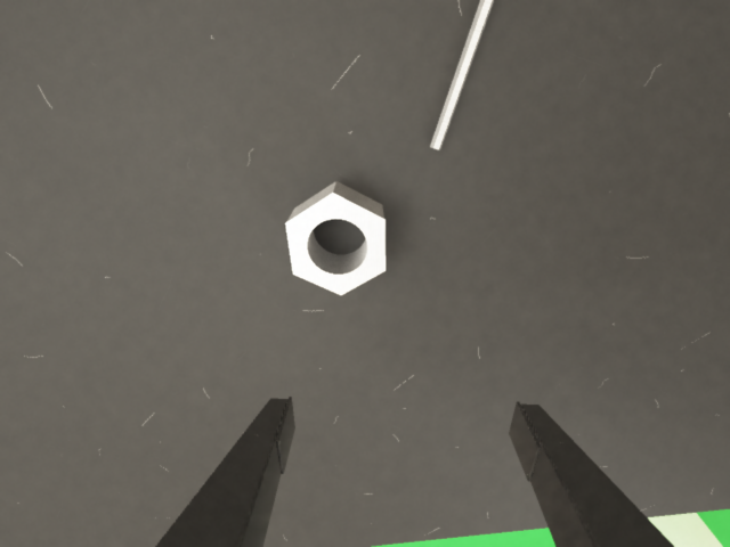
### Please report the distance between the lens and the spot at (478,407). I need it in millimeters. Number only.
212

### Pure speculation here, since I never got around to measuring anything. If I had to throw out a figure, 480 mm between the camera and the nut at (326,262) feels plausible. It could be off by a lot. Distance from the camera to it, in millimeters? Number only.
155

